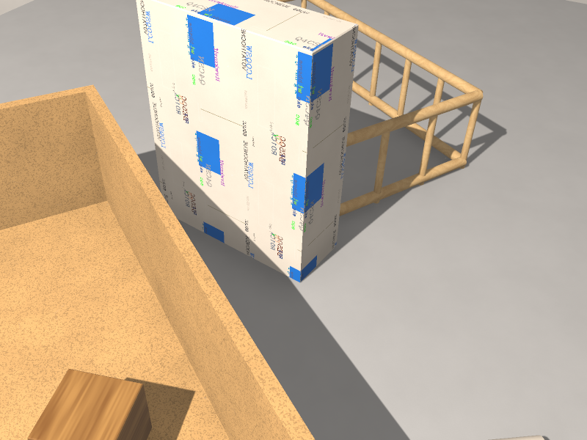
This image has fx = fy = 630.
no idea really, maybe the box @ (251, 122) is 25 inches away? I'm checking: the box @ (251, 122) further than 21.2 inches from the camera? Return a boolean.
False
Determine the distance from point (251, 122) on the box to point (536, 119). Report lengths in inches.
17.2 inches
